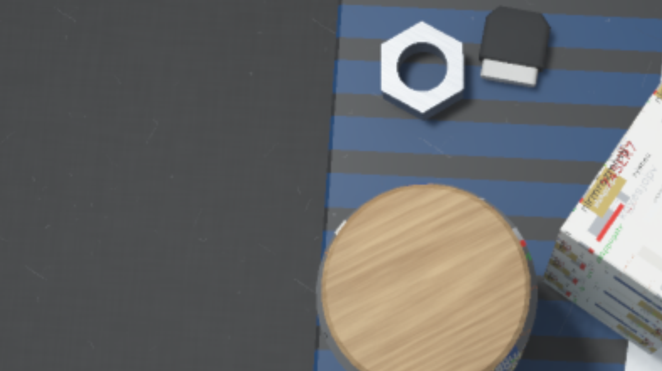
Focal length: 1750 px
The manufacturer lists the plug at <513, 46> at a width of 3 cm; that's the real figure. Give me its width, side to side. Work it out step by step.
Actual size = 3.0 cm (from the question)
No estimate is needed, so the answer is 3.0 cm.
